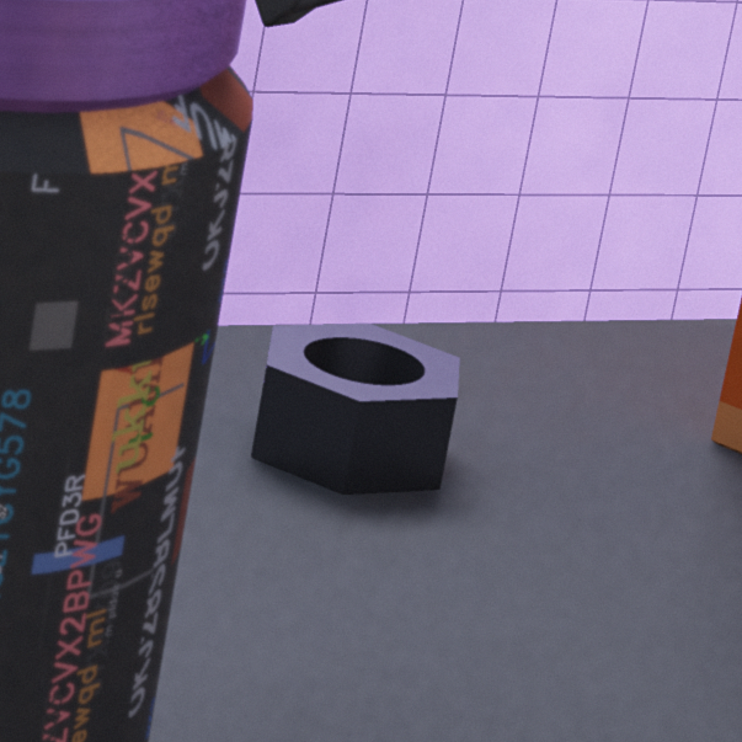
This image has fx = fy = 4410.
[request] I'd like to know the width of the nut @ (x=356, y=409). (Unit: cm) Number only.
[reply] 3.2
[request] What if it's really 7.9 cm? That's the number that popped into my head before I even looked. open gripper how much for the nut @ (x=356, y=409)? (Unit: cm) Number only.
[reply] 3.2
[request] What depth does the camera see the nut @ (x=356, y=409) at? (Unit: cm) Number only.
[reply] 72.3
